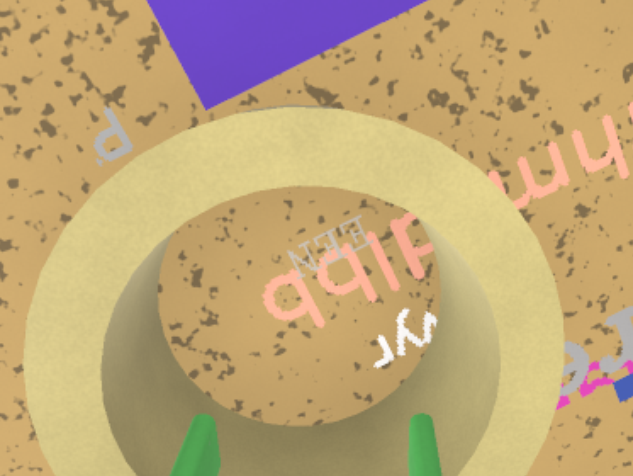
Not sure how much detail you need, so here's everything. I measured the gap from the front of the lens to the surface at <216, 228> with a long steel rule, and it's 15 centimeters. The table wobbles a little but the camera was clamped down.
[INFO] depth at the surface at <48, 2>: 13.7 centimeters
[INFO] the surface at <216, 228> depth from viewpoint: 15 centimeters
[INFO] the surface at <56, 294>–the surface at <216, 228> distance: 5.2 centimeters
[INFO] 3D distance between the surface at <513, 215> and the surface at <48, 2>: 11.1 centimeters
